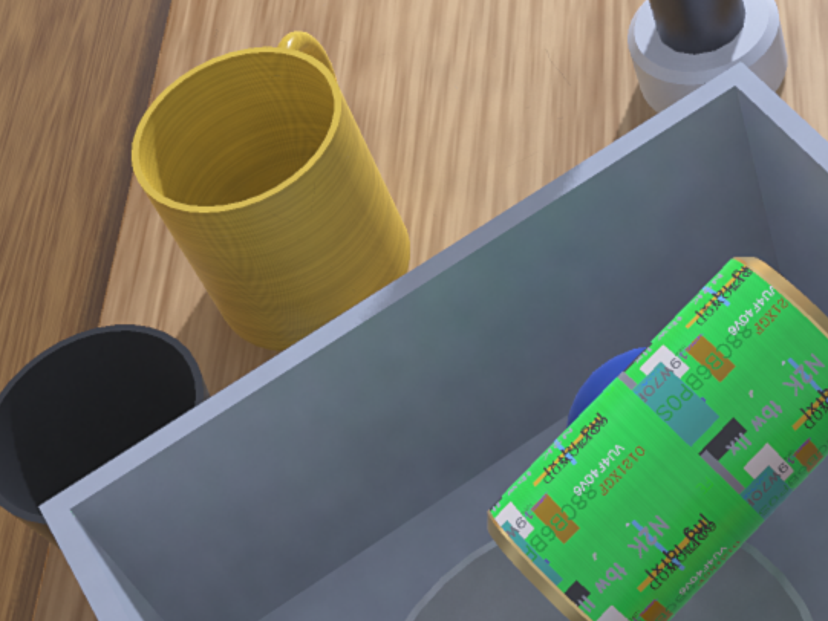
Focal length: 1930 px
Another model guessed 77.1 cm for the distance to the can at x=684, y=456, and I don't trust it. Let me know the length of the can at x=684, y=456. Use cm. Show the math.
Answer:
Distance from the camera ≈ 59.0 cm
Edge pixels: (548, 597), (823, 313)
Span in the image = sqrt((823 - 548)^2 + (597 - 313)^2) = 395 px
True span = distance from the camera * span in the image / focal length = 59.0 * 395 / 1930 = 12.1 cm
